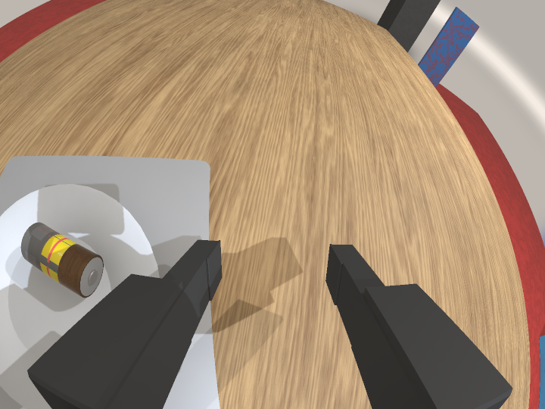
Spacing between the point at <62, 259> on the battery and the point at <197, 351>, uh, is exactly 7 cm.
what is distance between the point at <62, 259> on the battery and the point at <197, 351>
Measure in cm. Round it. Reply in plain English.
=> Straight-line distance, the point at <62, 259> on the battery to the point at <197, 351>: 7 cm.
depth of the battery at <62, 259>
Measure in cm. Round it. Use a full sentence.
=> The battery at <62, 259> is at a depth of 7 cm.
